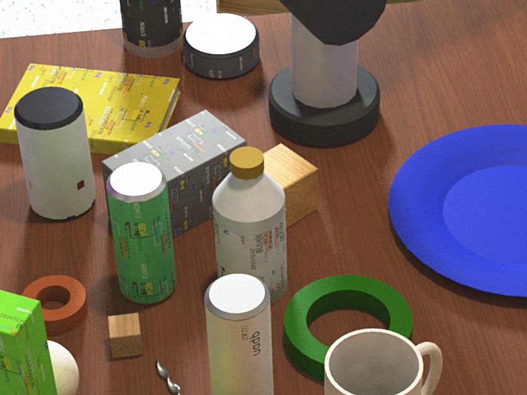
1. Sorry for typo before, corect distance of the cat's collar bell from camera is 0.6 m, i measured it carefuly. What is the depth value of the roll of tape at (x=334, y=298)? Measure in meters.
1.35
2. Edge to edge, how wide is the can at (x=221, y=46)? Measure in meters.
0.08
